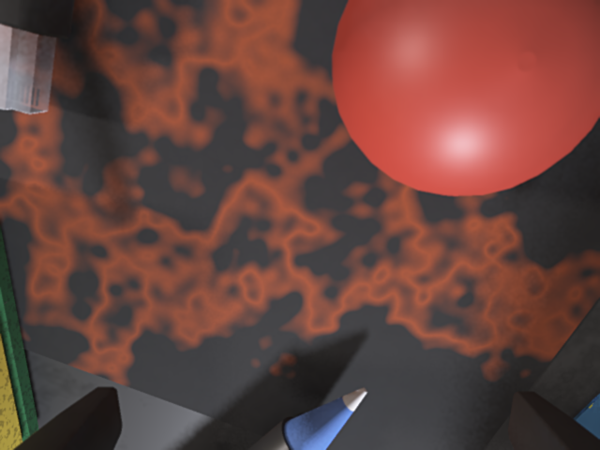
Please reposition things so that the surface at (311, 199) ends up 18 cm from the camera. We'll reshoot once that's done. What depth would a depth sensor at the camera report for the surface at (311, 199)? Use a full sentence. The depth of the surface at (311, 199) is 10.3 cm.
